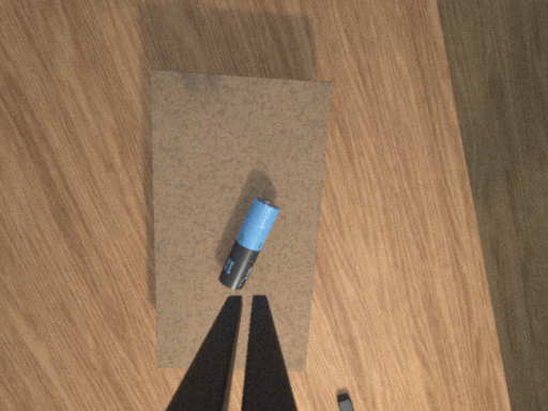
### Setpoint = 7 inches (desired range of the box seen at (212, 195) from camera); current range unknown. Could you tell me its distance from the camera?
8.2 inches

